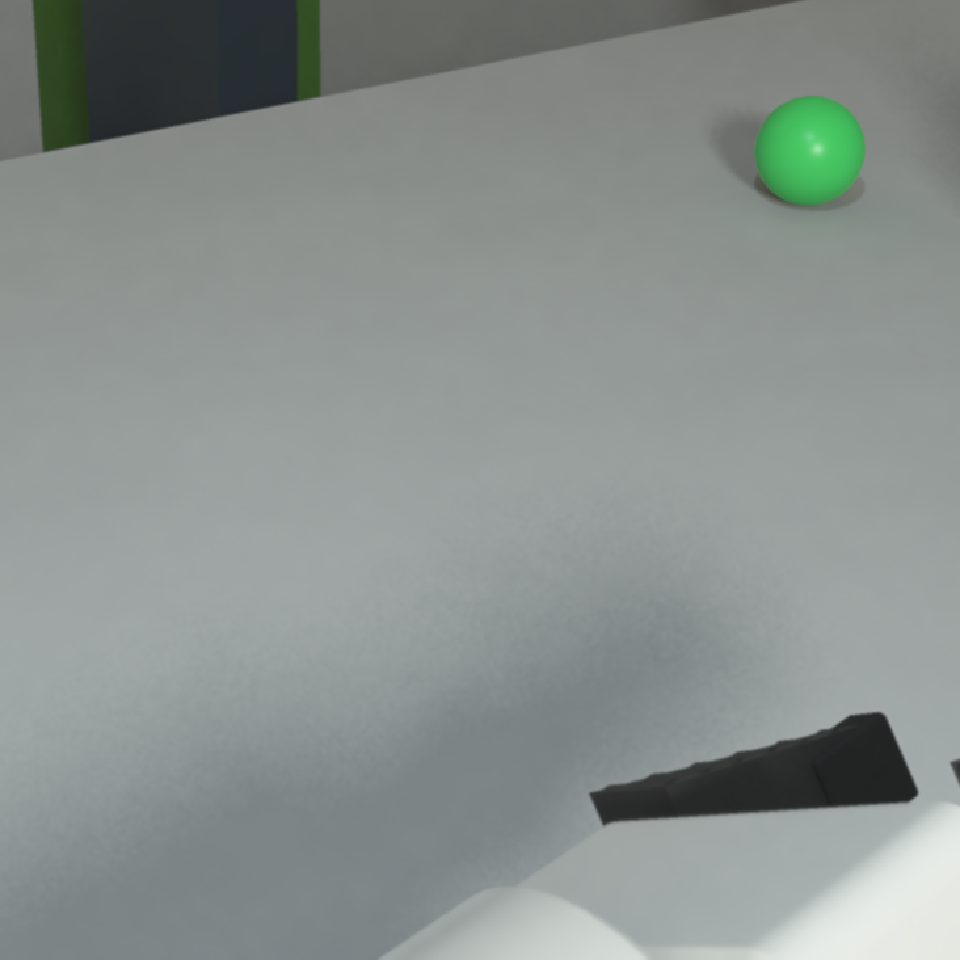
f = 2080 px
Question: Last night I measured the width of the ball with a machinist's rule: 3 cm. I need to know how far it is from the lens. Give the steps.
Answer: Physical size ≈ 3.0 cm (as stated)
Endpoints: (754, 150), (864, 150)
Size in the image = 864 - 754 = 110 px
Distance = focal length * physical size / size in the image = 2080 * 3.0 / 110 = 56.7 cm
